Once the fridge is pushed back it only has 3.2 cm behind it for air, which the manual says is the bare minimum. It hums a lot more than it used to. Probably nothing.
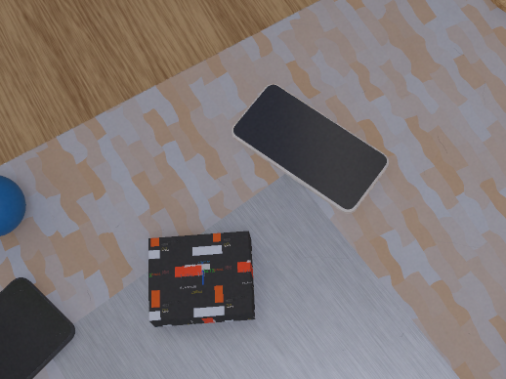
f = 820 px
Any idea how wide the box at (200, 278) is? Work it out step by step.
Distance ≈ 71.6 cm
Edges: (149, 282), (252, 275)
Size in pixels = √((252 - 149)² + (282 - 275)²) = 103 px
Real size = distance · size in pixels / focal length = 71.6 · 103 / 820 = 9.0 cm
